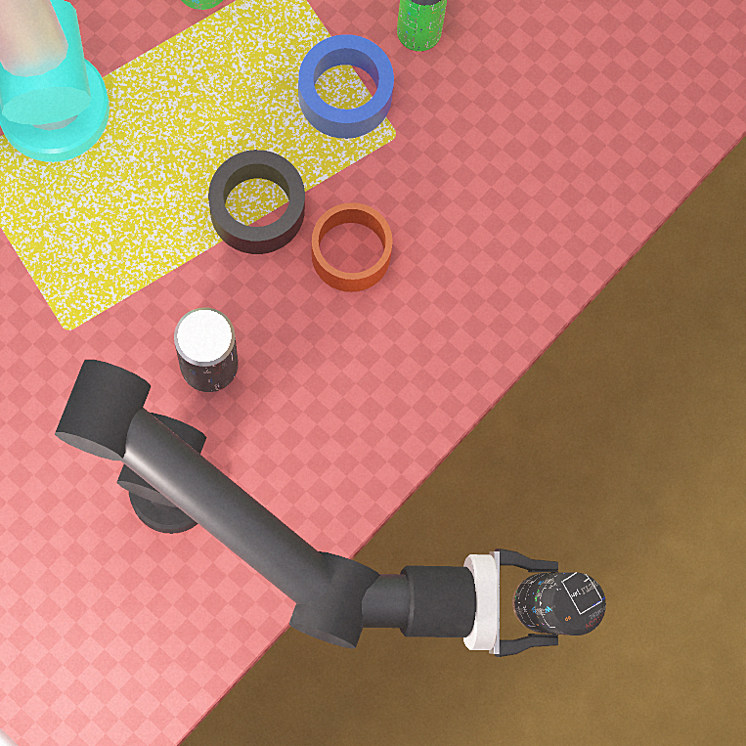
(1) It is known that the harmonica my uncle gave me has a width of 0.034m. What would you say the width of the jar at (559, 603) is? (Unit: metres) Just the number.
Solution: 0.06
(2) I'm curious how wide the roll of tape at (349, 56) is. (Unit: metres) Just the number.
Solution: 0.11
